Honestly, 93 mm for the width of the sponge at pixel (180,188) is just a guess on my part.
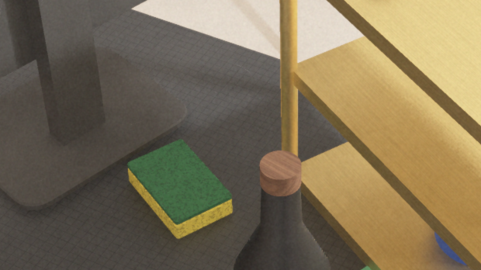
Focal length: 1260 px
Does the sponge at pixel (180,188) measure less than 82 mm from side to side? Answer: Yes.
